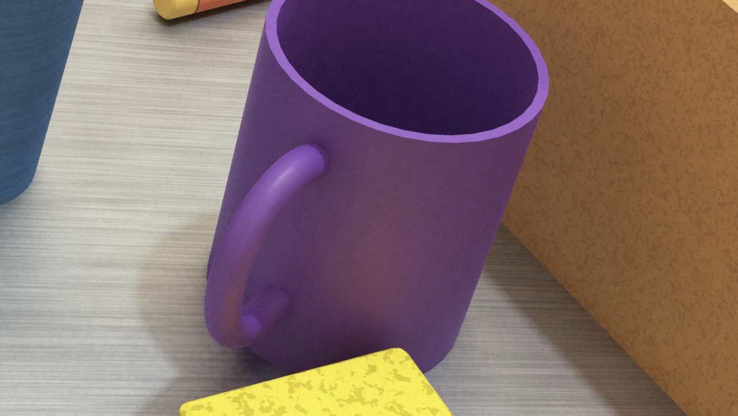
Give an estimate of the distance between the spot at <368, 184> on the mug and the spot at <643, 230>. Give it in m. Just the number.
0.108
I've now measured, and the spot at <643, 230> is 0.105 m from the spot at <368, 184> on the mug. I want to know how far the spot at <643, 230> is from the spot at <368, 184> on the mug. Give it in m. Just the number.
0.105
